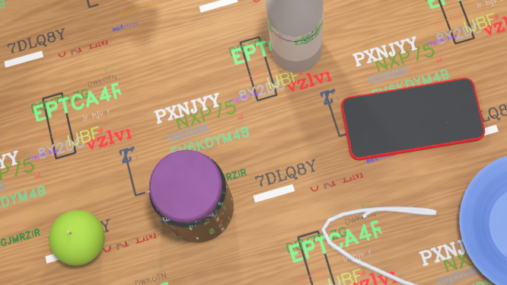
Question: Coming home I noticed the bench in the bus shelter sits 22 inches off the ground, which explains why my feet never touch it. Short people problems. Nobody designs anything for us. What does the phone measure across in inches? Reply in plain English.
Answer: 2.9 inches wide.

